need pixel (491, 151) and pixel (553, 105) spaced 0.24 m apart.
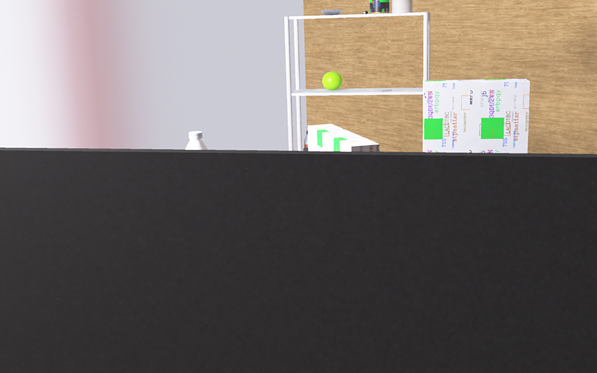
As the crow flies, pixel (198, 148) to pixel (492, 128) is 0.65 m.
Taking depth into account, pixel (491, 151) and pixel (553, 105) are 3.37 m apart.
